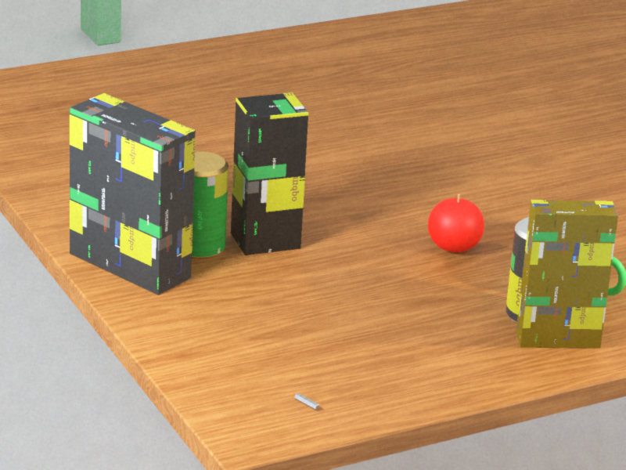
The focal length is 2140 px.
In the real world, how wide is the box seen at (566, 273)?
0.1 meters
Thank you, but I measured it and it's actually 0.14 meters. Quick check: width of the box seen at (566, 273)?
0.14 meters
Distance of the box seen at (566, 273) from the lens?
3.45 meters
